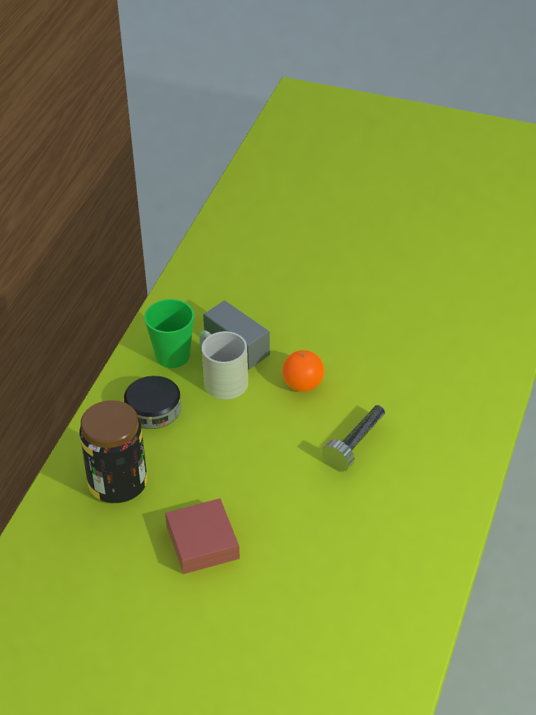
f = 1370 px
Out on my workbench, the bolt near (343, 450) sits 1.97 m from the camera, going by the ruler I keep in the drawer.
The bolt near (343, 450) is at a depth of 1.97 m.
